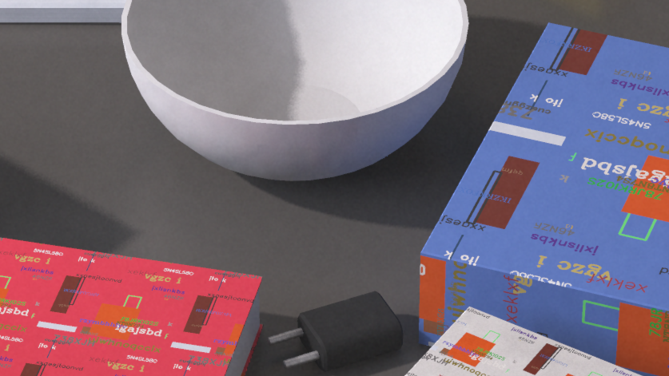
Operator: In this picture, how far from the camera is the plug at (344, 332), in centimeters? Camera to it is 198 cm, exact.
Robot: 198
